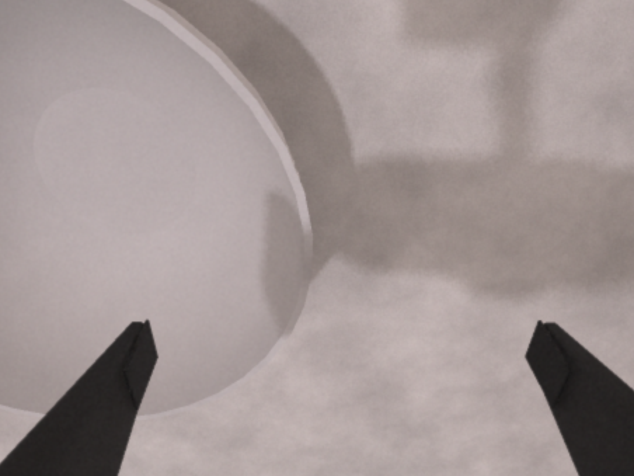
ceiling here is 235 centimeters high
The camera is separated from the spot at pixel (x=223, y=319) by 22 centimeters.
